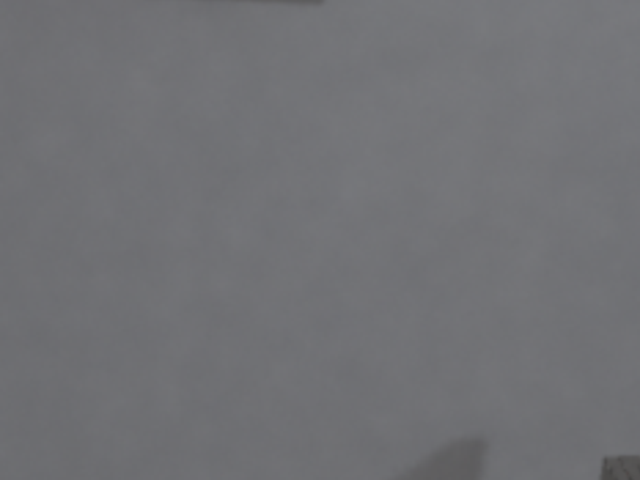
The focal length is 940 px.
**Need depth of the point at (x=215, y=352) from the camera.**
That's 16.9 centimetres.

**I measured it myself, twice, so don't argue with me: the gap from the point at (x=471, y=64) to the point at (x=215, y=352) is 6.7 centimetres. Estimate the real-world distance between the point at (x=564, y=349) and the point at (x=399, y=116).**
I get 5.5 centimetres.

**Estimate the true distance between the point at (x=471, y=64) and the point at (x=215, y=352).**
6.7 centimetres

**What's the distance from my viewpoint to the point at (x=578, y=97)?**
Depth: 15.1 centimetres.

